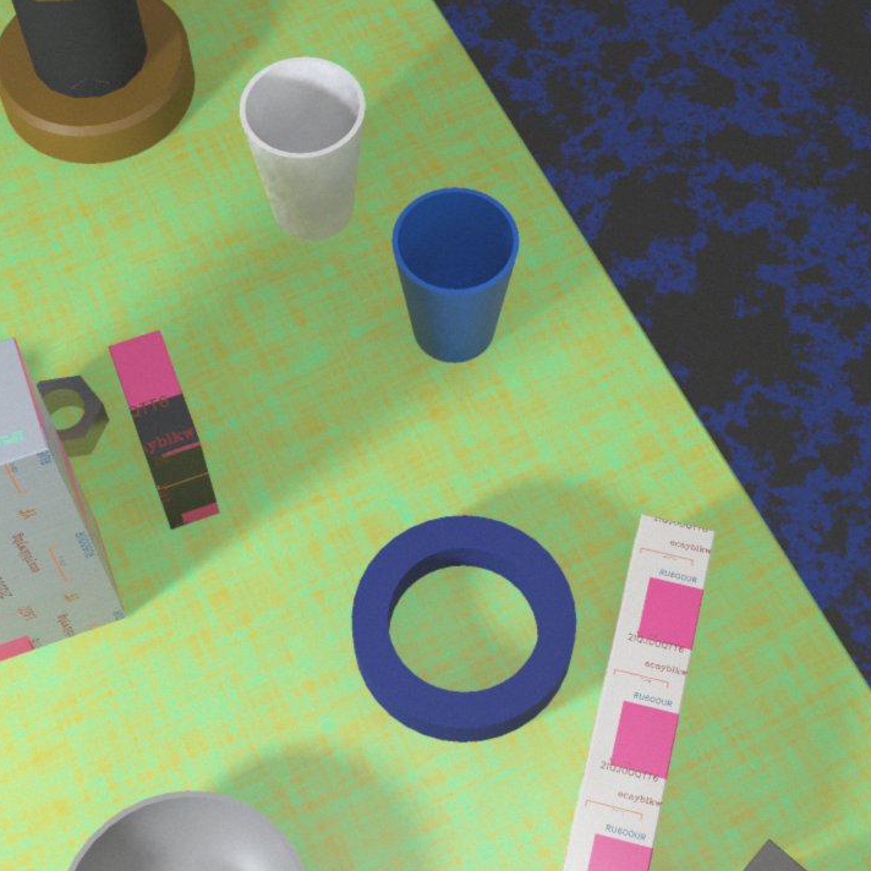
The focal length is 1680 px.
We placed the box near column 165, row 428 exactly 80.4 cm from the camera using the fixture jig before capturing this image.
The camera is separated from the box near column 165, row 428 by 80.4 cm.
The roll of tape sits 84.3 cm from the camera.
